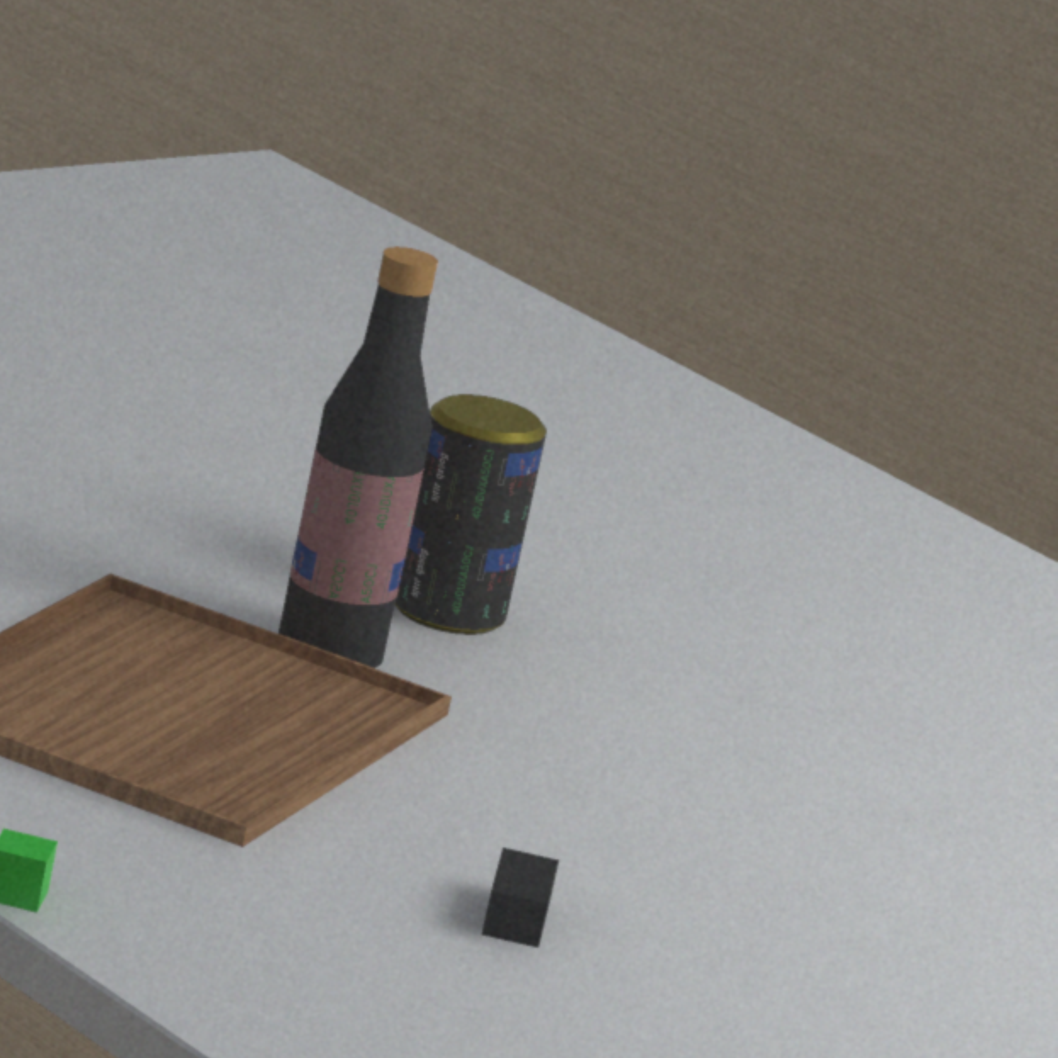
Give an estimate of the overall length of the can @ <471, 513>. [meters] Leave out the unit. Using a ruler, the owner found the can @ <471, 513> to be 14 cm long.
0.14
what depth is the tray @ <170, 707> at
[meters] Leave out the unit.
3.4
